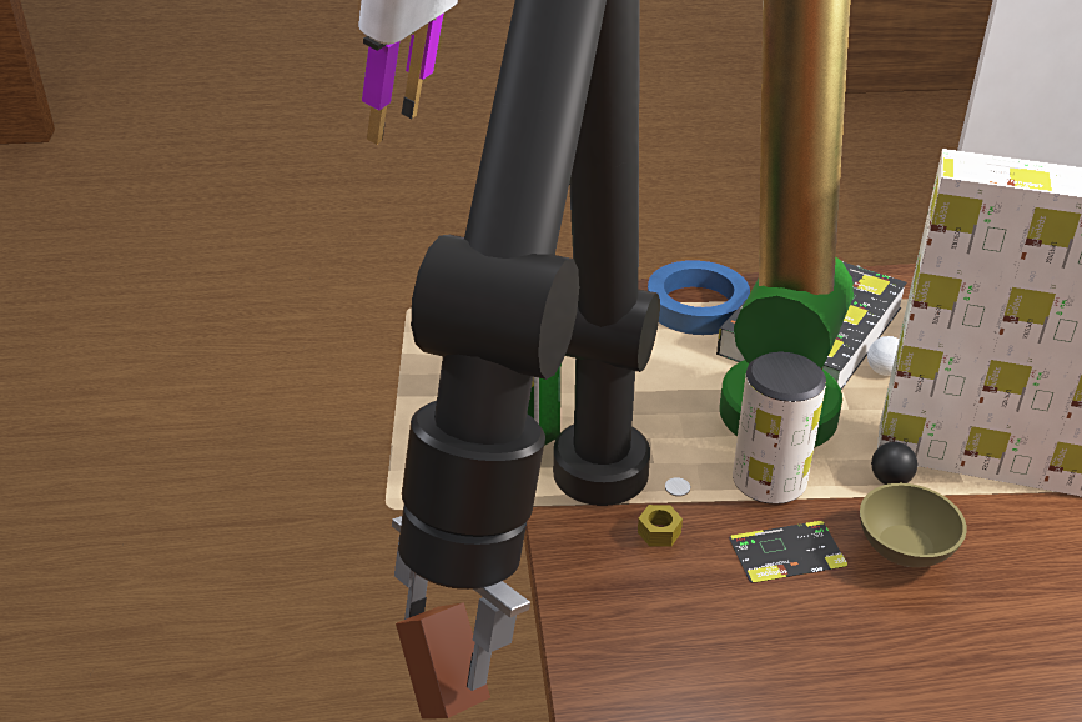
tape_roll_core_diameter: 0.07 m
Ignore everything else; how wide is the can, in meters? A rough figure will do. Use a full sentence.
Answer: Measured across, the can comes to 0.06 m.
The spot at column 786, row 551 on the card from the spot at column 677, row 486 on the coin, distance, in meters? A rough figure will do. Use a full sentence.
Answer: Going straight from the spot at column 786, row 551 on the card to the spot at column 677, row 486 on the coin covers 0.11 m.
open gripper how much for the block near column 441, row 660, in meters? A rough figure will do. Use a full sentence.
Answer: The block near column 441, row 660 has a width of 0.04 m.
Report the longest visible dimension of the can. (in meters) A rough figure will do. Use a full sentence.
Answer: The true length of the can, not its pixel size, is 0.13 m.
